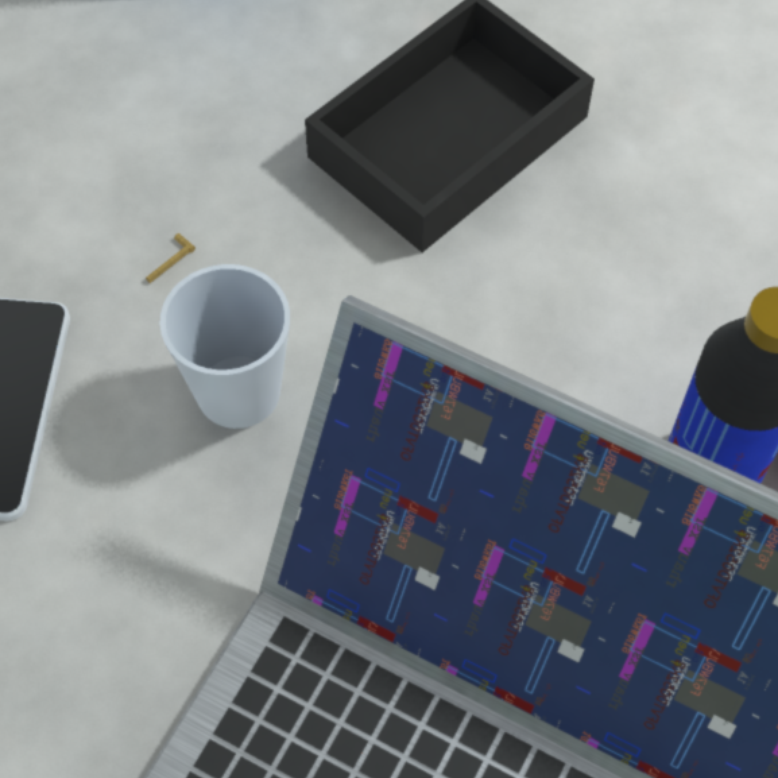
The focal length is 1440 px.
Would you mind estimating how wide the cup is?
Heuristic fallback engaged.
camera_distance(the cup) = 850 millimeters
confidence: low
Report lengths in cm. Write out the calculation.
Distance ≈ 78.6 cm
Edges: (180, 372), (289, 313)
Apparent size = √((289 − 180)² + (372 − 313)²) = 124 px
Real size = distance × apparent size ÷ focal length = 78.6 × 124 ÷ 1440 = 6.8 cm
